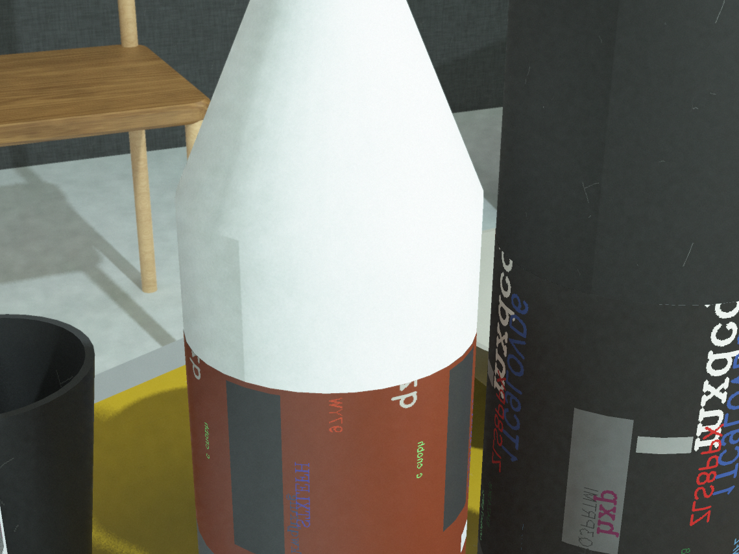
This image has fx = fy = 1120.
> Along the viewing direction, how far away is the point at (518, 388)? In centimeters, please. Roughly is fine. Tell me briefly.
Approximately 33 cm.
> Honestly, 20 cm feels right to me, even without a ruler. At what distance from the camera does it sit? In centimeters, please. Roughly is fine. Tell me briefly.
Looks like 33 cm.
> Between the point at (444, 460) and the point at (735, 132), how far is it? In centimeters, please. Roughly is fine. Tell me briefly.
Just about 11 cm.
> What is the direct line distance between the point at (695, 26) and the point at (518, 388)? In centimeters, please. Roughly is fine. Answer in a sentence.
It comes to 12 cm.
